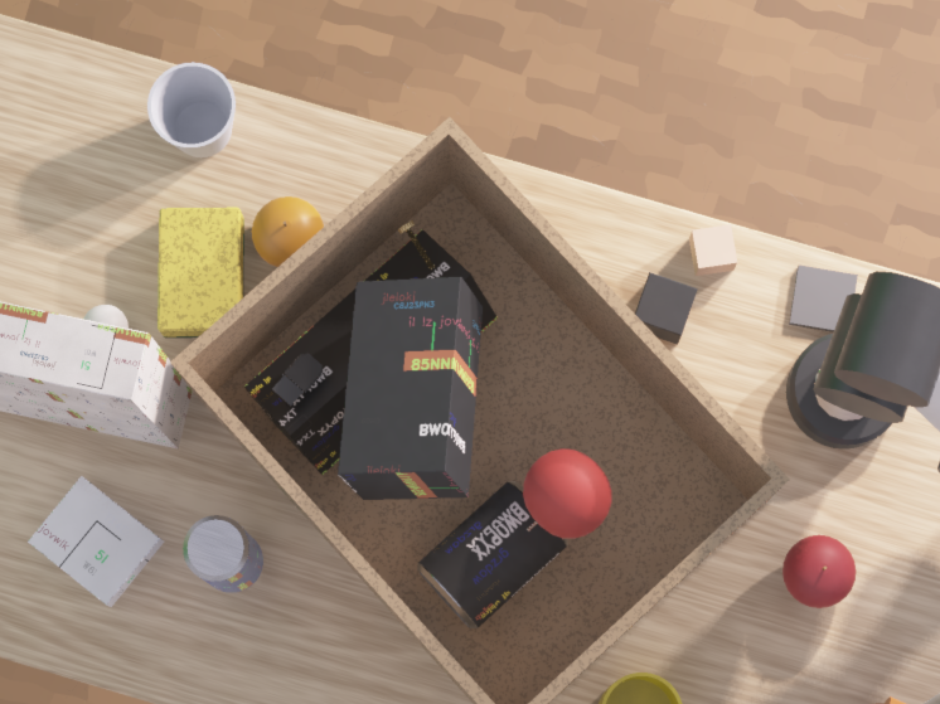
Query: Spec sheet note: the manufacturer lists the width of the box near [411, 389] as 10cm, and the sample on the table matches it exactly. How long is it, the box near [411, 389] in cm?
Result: 17cm end to end.
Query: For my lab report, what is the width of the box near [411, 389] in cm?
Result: Based on your figure, 10cm.
